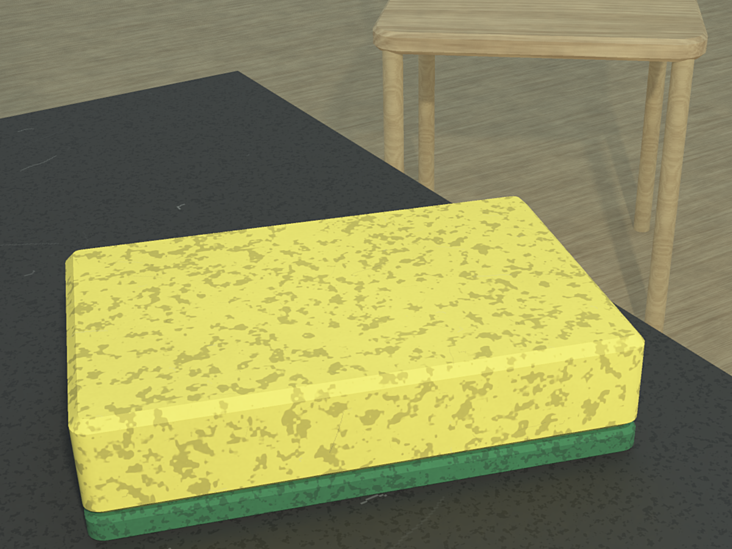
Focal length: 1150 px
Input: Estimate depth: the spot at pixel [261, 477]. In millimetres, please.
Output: 221
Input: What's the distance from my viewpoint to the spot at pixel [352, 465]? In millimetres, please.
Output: 225
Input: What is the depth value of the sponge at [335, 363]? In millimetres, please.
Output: 222
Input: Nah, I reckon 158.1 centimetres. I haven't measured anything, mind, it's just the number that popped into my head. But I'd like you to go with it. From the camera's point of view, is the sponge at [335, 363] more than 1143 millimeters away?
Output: no
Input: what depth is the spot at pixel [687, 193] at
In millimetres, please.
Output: 2146
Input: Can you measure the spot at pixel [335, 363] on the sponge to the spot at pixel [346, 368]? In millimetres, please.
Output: 3
